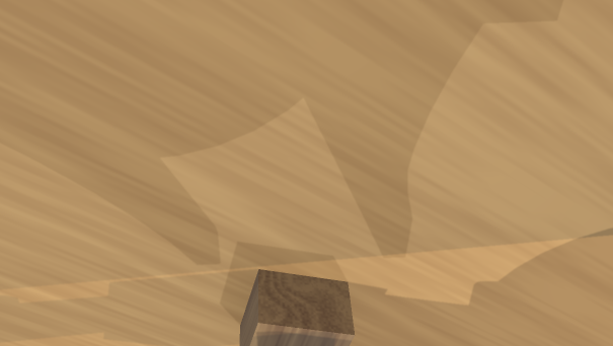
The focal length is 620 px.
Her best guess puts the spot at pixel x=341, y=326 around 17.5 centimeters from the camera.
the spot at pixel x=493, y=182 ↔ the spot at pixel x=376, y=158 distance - 2.6 centimeters
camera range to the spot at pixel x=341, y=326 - 13.8 centimeters
